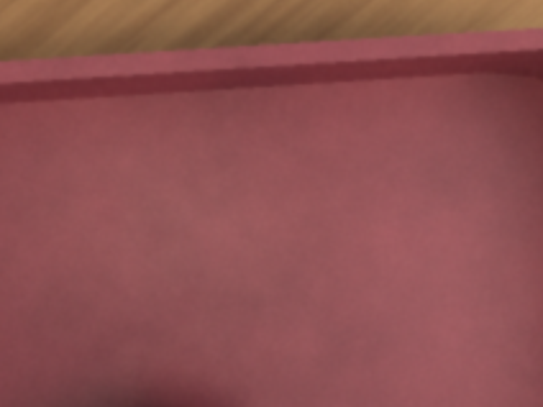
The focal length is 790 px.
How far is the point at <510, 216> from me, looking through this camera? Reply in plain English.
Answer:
The point at <510, 216> has a depth from the camera of 22.1 cm.
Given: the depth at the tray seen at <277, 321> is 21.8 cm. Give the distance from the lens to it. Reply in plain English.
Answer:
Relative to the camera, the tray seen at <277, 321> sits at a depth of 21.8 cm.
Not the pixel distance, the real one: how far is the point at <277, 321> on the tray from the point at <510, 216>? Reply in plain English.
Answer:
Measured in 3D, the distance from the point at <277, 321> on the tray to the point at <510, 216> is 7.1 cm.
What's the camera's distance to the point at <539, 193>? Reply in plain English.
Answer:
The point at <539, 193> sits 22.2 cm from the camera.
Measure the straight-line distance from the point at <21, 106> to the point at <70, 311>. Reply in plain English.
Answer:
A straight line from the point at <21, 106> to the point at <70, 311> would be 5.6 cm long.
